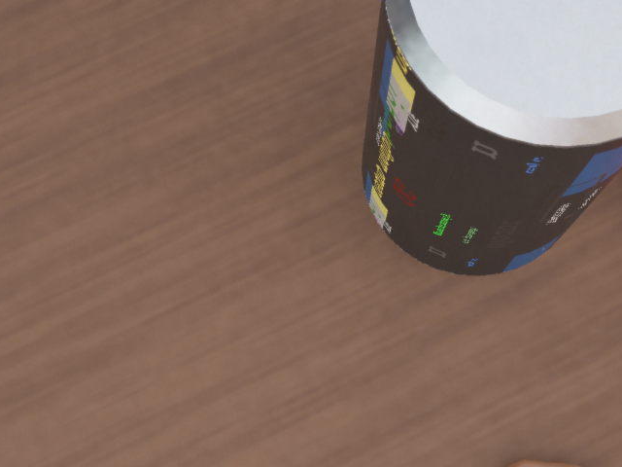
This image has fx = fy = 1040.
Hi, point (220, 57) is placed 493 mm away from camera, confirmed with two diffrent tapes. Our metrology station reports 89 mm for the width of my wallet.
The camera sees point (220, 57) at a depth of 493 mm.
